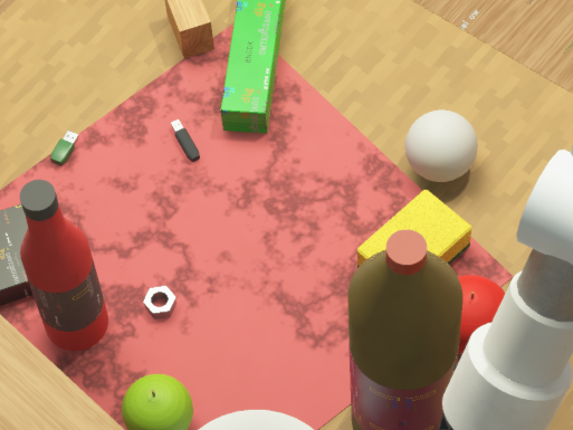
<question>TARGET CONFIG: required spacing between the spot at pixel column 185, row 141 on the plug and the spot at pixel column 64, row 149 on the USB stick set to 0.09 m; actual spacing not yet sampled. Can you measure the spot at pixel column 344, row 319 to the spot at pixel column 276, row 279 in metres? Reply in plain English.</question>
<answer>0.08 m or so.</answer>
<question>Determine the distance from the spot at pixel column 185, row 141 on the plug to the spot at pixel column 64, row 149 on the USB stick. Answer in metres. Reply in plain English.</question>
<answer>The distance is about 0.12 m.</answer>
